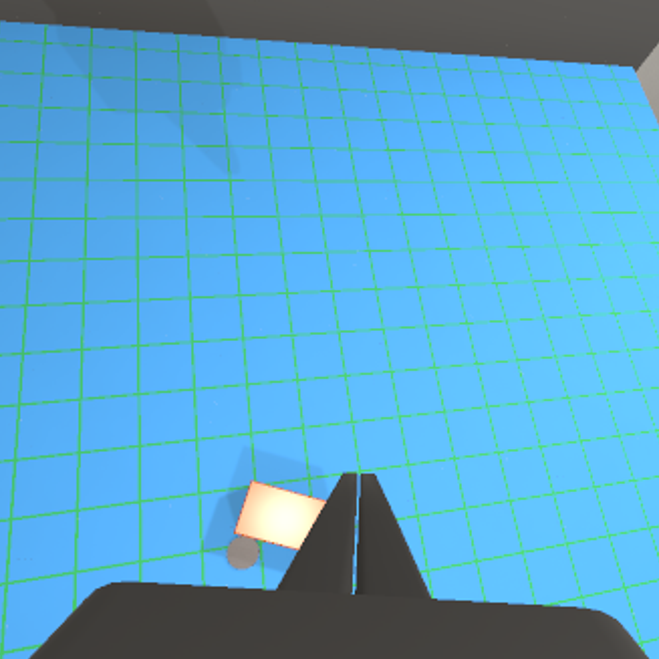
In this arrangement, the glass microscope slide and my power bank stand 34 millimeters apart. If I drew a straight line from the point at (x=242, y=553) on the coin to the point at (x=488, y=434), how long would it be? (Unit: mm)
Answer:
Estimated: 249 millimeters.
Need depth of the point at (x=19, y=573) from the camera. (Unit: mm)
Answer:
Its depth is about 290 millimeters.
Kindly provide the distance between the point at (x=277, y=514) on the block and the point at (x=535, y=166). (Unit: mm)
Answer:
Somewhere around 518 millimeters.
